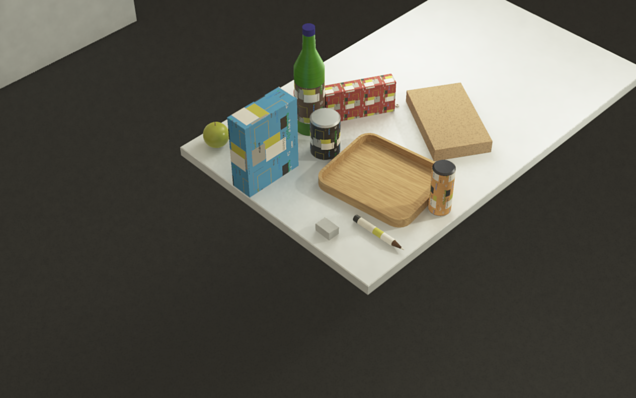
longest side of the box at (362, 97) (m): 0.18
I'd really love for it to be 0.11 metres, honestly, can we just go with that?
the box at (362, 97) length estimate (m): 0.18
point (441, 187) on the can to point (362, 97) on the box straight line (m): 0.4
